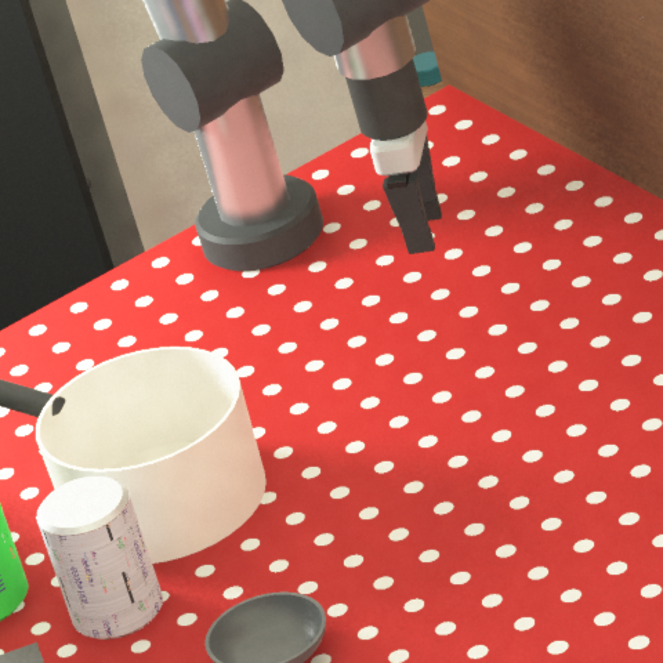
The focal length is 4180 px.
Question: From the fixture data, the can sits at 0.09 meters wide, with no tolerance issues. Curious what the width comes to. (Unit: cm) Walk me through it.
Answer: Real size = 9.0 cm (given)
So the width is 9.0 cm.
